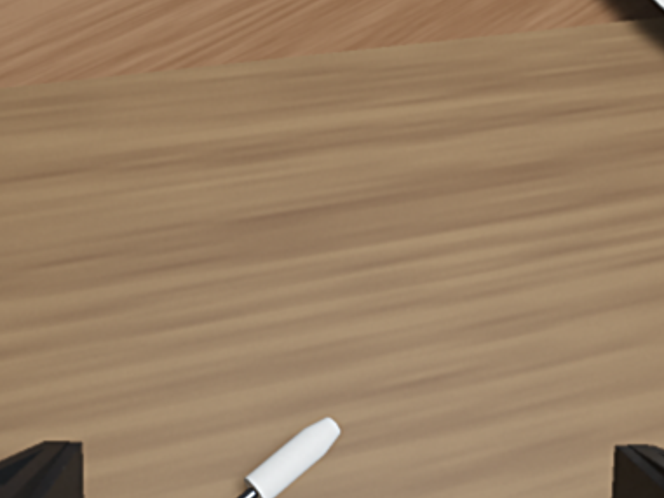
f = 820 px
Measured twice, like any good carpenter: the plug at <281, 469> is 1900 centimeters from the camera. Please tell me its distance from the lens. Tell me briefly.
Roughly 20.8 centimeters. The 1900 centimeters figure must have the wrong number or unit.
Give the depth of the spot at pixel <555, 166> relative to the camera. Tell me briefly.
28.4 centimeters.
